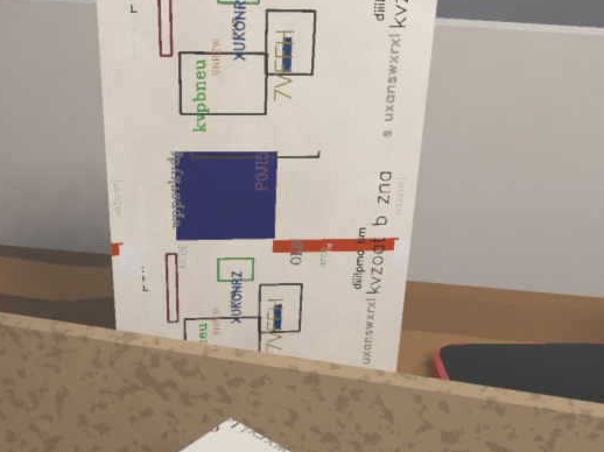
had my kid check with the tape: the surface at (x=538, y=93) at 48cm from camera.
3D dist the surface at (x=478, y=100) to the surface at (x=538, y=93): 3.2cm.
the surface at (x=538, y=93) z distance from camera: 48cm.
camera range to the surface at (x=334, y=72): 22cm.
